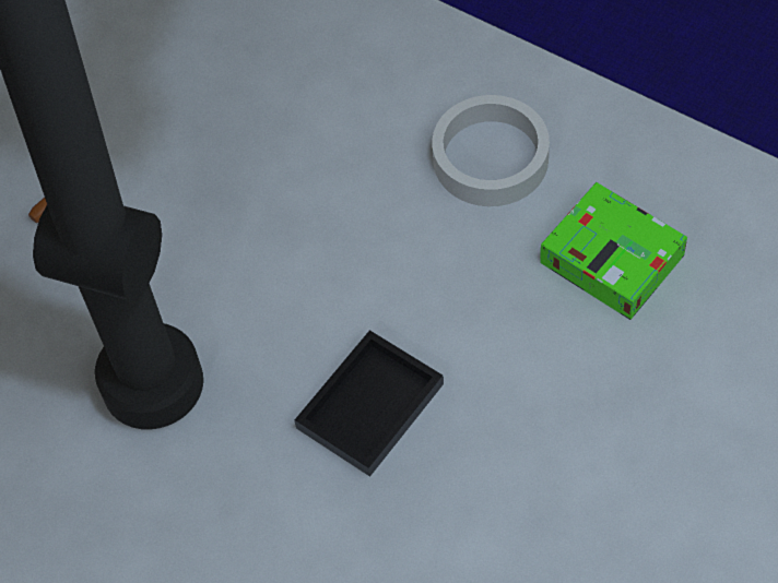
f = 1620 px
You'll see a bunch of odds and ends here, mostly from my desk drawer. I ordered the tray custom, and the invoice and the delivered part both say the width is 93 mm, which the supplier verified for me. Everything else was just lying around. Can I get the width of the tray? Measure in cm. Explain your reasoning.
Actual span = 9.3 cm (given)
Answer: 9.3 cm
